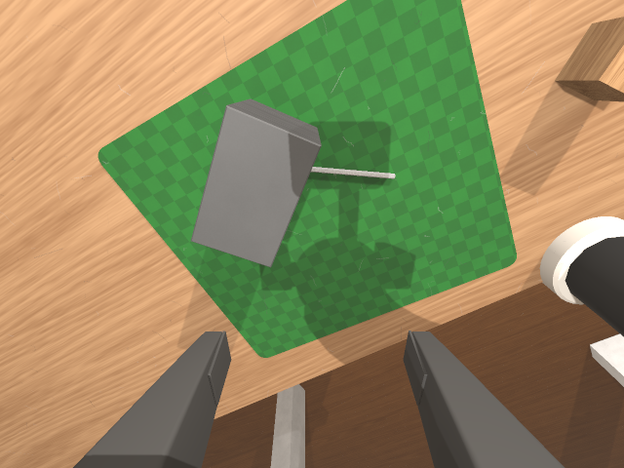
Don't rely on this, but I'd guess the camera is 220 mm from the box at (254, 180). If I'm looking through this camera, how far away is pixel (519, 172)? The distance from the camera to pixel (519, 172) is 261 mm.
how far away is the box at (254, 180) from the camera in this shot The camera sees the box at (254, 180) at a depth of 178 mm.
